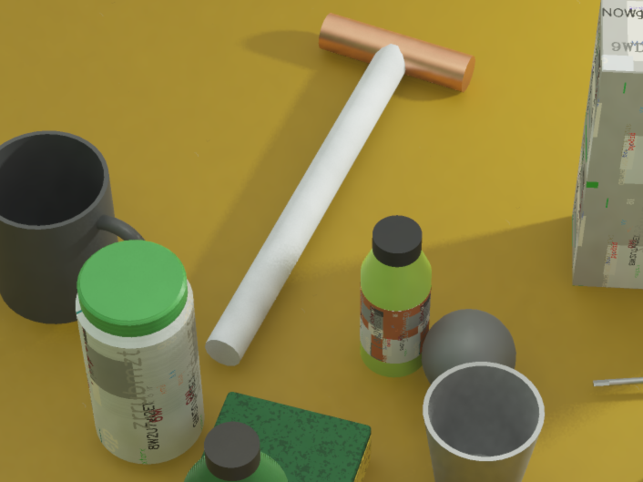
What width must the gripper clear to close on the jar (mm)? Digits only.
66

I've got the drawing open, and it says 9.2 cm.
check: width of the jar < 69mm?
No

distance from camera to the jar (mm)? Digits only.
1646

